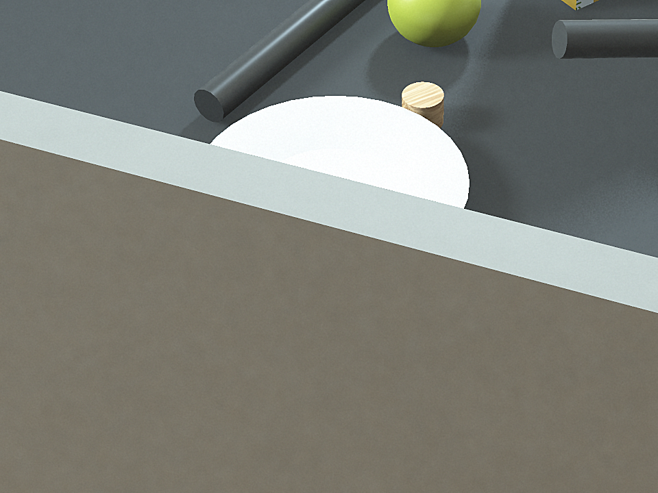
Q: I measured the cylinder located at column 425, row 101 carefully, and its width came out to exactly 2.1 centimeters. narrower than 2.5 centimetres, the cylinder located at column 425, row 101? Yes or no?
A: Yes.
